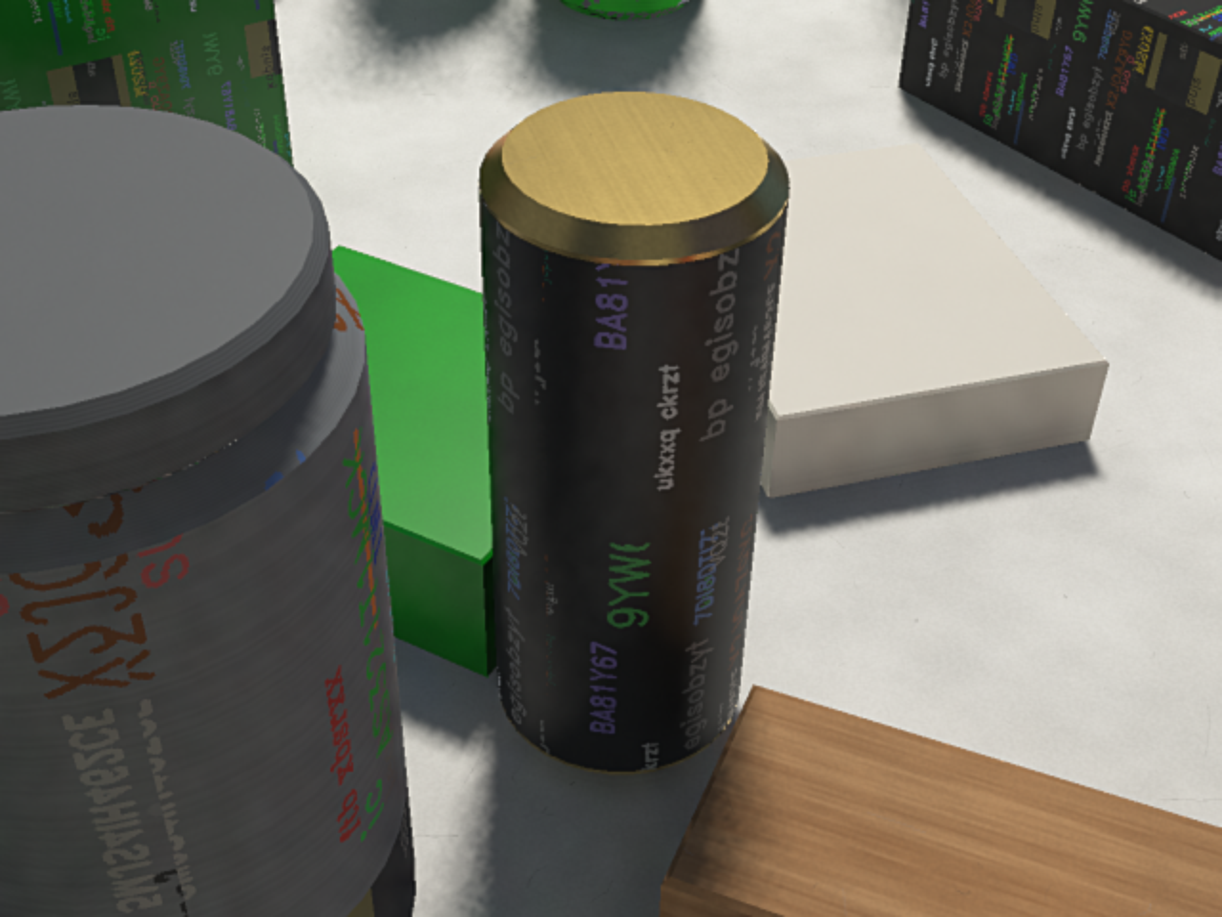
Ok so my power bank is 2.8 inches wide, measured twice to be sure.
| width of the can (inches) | 2 |
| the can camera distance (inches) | 11.1 |
